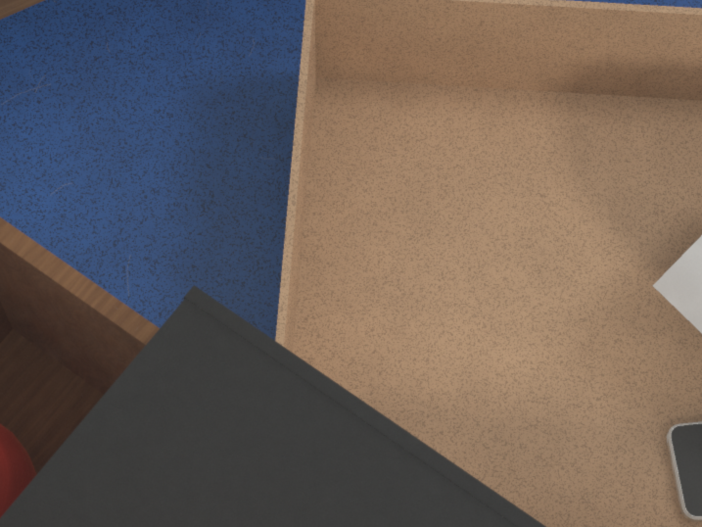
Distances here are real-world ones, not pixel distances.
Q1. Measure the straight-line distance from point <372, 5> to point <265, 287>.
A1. about 220 millimeters

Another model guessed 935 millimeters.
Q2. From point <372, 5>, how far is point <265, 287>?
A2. about 220 millimeters

